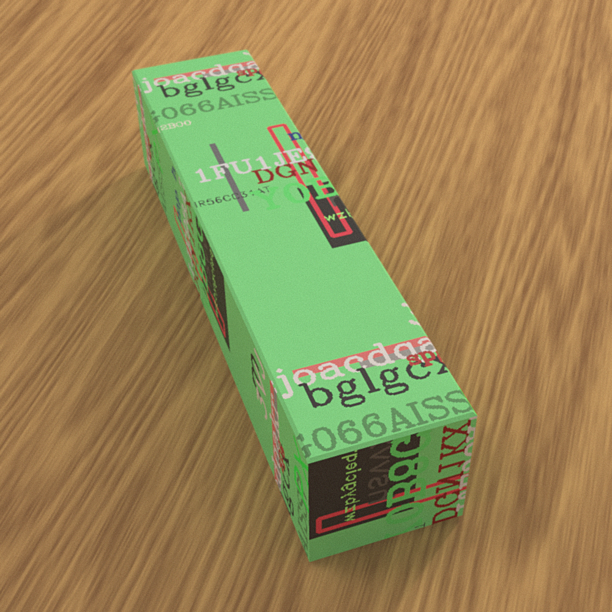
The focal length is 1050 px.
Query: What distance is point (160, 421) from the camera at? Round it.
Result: ~29 centimeters.
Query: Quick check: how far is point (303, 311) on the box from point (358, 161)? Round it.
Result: ~13 centimeters.
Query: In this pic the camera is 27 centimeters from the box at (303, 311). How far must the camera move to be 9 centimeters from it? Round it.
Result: 18 centimeters.
